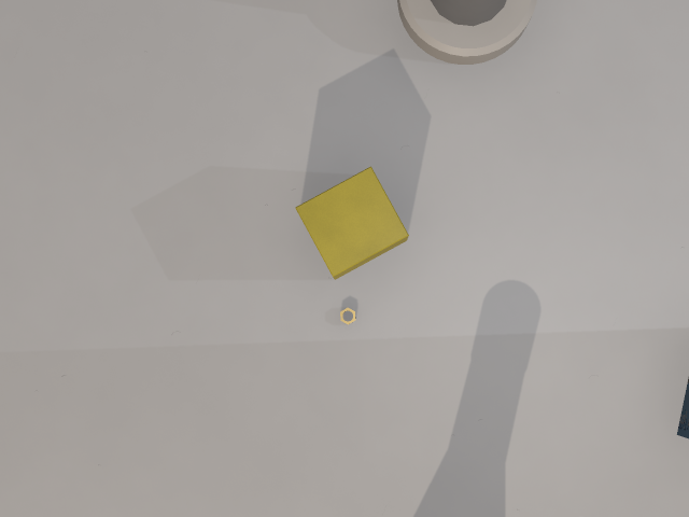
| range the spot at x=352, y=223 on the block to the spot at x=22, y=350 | 234 mm |
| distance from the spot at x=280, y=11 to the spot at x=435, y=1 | 110 mm |
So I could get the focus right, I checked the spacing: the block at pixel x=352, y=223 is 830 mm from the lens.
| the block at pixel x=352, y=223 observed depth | 830 mm |
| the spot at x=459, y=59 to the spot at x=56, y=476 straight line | 373 mm |
